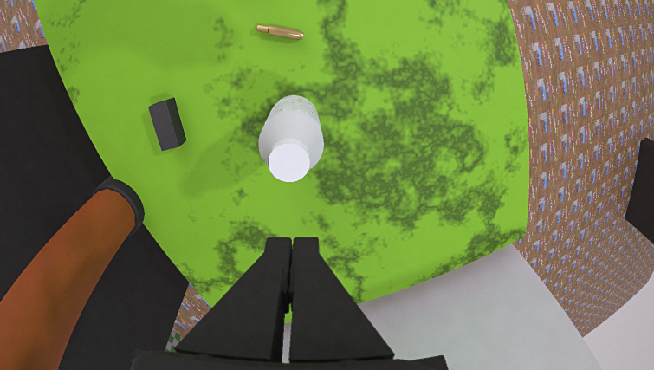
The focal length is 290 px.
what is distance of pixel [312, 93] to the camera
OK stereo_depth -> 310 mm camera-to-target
310 mm
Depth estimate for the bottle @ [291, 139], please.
208 mm
